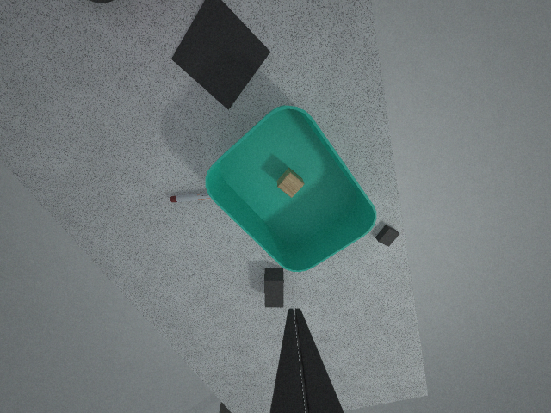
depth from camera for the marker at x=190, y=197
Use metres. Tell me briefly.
0.371 m, roughly.
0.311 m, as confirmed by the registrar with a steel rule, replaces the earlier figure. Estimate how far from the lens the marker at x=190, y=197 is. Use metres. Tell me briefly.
0.311 m, as you mentioned.
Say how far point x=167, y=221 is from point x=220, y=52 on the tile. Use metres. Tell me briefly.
0.241 m
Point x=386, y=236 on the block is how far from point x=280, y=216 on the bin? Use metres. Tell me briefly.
0.167 m
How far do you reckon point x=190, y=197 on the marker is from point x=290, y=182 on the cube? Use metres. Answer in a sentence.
It comes to 0.144 m.
